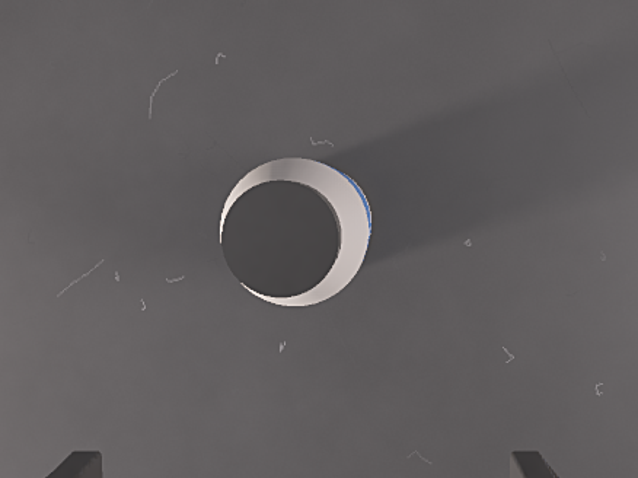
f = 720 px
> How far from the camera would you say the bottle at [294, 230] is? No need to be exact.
Close to 18 centimeters.
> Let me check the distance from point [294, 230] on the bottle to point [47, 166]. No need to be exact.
I get 14 centimeters.
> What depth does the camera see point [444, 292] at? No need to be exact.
27 centimeters from the camera.
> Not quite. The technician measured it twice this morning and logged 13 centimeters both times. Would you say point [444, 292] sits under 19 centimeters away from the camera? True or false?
true
